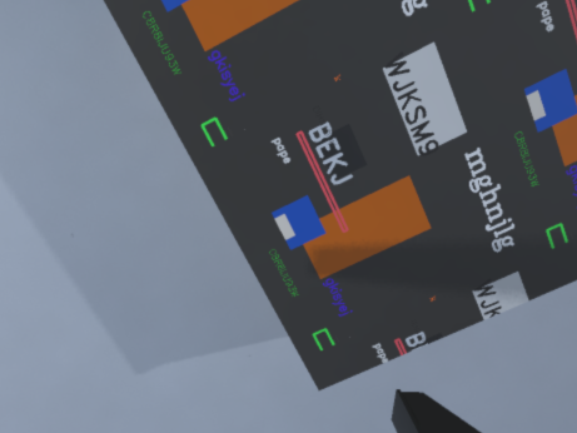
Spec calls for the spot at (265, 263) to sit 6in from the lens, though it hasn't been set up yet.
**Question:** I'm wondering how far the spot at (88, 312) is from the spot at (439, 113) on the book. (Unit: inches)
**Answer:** 5in

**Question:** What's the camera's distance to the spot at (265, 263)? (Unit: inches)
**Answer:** 7in

